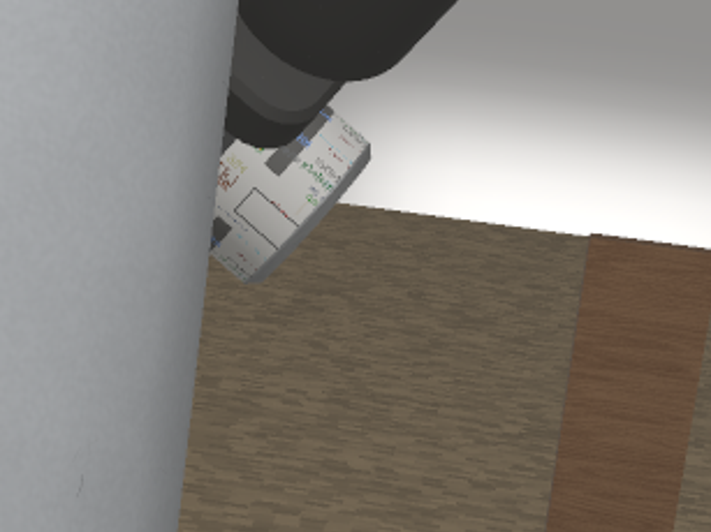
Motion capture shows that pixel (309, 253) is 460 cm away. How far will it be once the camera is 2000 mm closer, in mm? 2600 mm
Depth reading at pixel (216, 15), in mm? roughly 197 mm
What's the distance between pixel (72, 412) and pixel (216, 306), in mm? roughly 3934 mm
